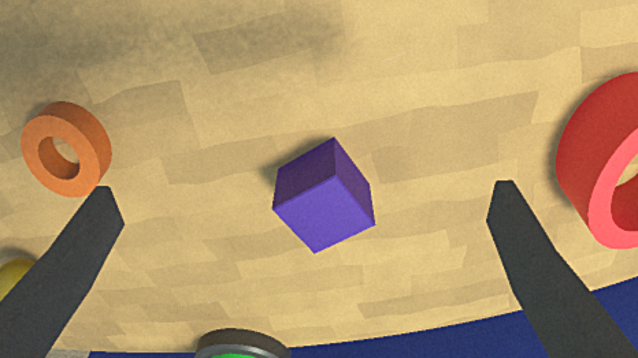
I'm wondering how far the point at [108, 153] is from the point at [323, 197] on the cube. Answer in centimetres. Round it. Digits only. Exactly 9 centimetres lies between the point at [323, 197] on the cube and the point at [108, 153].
9
